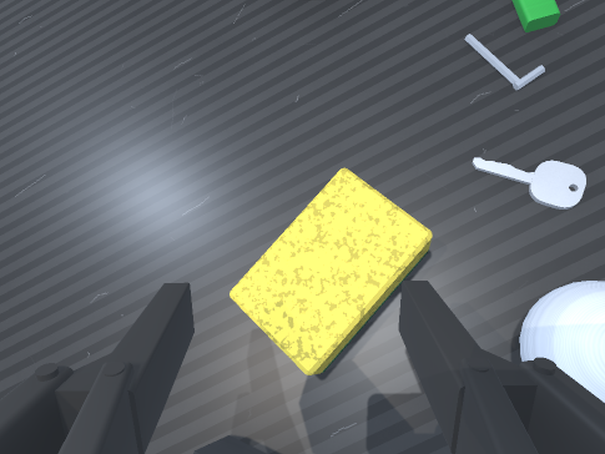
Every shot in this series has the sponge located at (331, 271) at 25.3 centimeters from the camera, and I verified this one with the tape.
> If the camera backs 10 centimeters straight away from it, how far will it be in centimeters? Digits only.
35.3
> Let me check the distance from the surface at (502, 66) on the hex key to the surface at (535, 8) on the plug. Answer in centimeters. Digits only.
4.8
